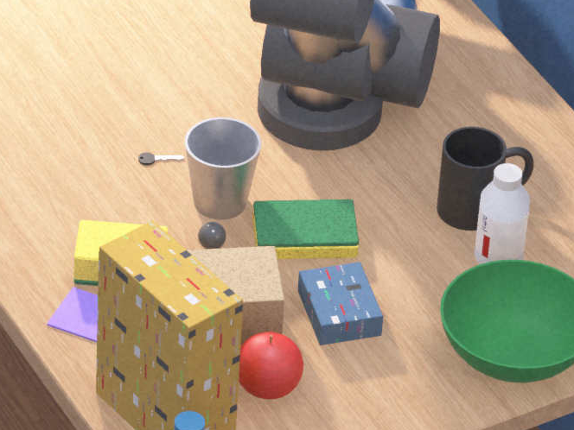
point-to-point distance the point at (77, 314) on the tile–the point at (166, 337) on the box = 0.28 m
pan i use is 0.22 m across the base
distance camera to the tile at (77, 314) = 4.11 m
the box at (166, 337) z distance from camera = 3.85 m
